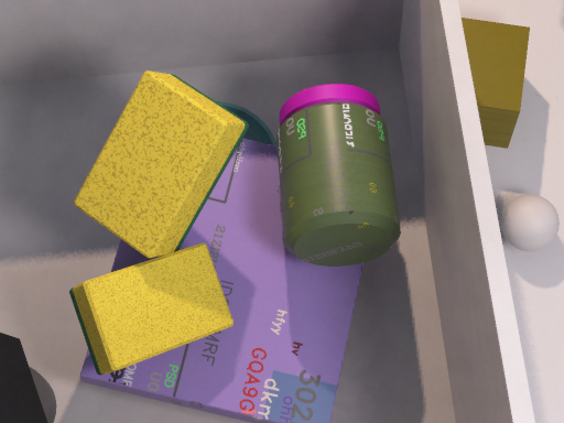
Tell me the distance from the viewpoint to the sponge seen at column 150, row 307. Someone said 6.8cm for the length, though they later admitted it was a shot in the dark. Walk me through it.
Physical span ≈ 9.3 cm
Opposite edges: (83, 331), (219, 284)
Span in pixels = sqrt((219 - 83)^2 + (331 - 284)^2) = 144 px
Focal length ≈ 1070 px
Distance from the camera = focal length * physical span / span in pixels = 1070 * 9.3 / 144 = 69.1 cm
